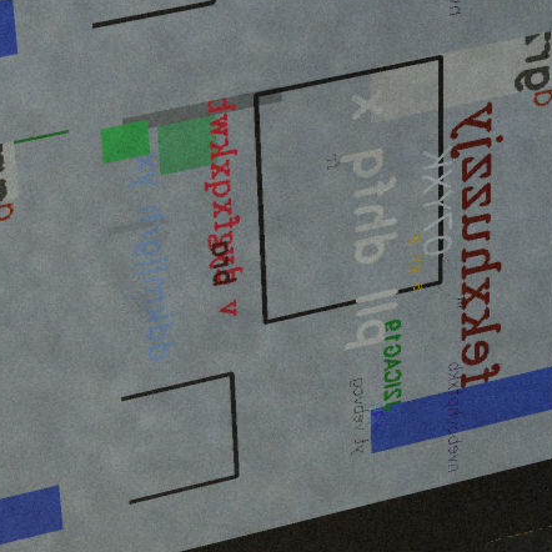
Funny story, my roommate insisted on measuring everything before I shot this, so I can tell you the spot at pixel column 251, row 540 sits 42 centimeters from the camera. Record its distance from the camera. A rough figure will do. 42 centimeters.
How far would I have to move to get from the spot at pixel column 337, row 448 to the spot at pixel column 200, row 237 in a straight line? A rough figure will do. ~4 centimeters.
